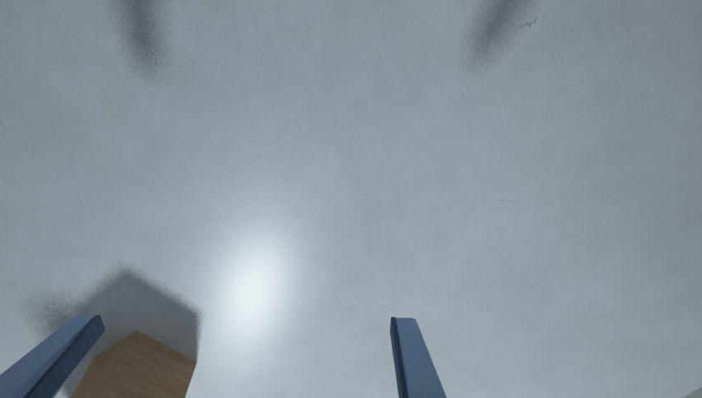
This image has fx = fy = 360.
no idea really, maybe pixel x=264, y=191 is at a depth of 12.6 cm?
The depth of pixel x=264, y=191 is 14.6 cm.
